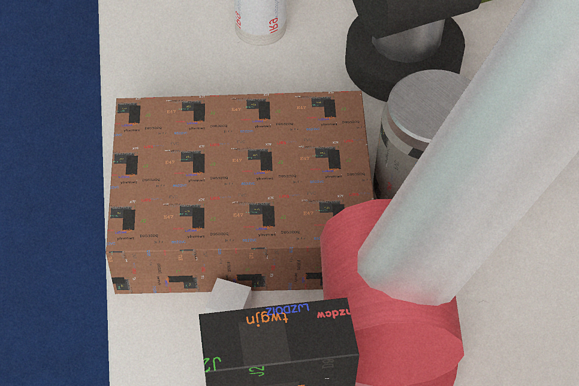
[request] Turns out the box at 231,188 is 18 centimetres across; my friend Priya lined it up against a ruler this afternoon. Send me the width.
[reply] 18 centimetres
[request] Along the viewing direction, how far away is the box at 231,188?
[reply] 73.4 centimetres
